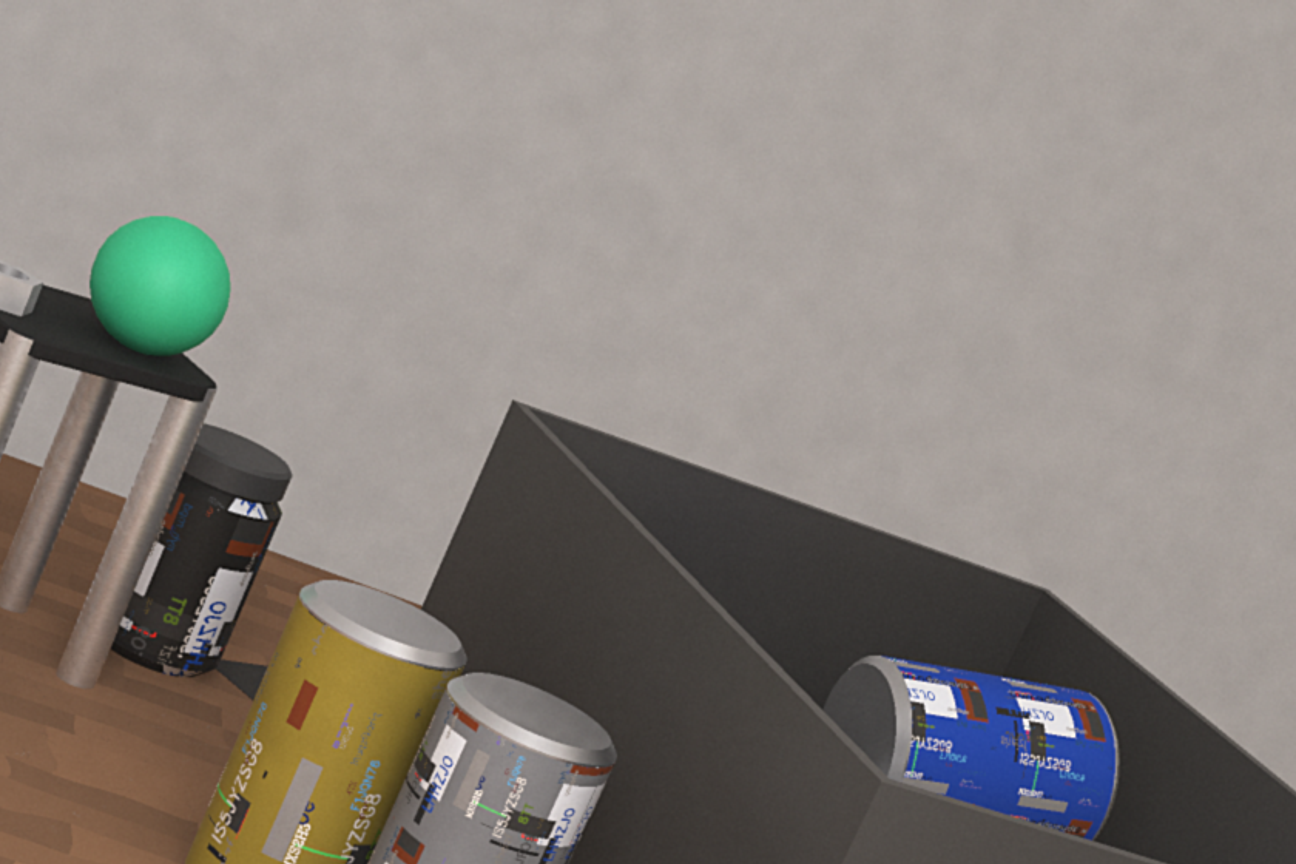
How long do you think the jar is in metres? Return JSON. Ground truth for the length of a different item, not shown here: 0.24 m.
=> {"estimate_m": 0.109}
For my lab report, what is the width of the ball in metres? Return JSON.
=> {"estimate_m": 0.056}
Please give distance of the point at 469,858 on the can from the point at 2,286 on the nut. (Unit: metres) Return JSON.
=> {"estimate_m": 0.328}
